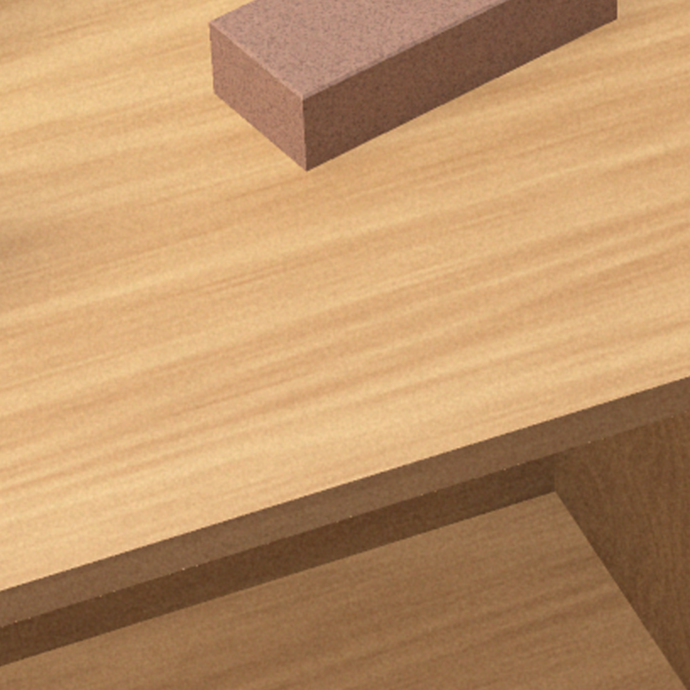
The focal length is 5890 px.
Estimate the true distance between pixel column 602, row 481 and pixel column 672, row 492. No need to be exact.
6cm

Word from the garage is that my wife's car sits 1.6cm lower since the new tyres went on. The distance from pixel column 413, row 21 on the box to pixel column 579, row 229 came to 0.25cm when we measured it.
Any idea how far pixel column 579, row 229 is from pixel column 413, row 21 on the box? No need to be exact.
Roughly 7cm. The 0.25cm figure must have the wrong number or unit.

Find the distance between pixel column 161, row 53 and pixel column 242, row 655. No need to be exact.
31cm

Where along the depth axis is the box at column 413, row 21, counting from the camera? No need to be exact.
153cm

